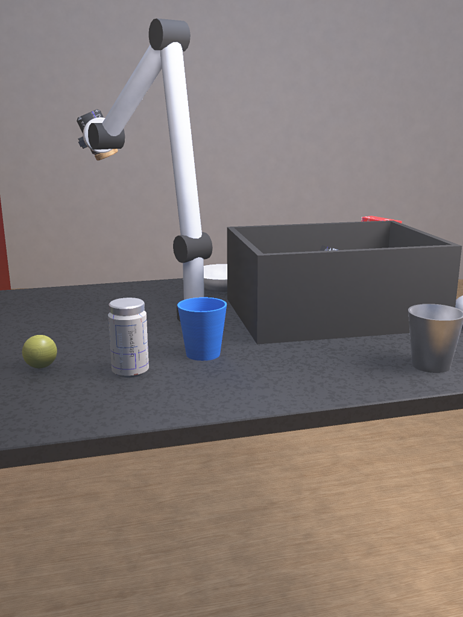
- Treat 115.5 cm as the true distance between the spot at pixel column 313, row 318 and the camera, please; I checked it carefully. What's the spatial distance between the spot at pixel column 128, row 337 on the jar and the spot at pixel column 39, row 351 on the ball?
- 15.7 cm.
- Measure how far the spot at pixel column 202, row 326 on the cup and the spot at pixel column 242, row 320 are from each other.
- 23.3 cm.
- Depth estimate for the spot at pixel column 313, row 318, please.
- 115.5 cm.
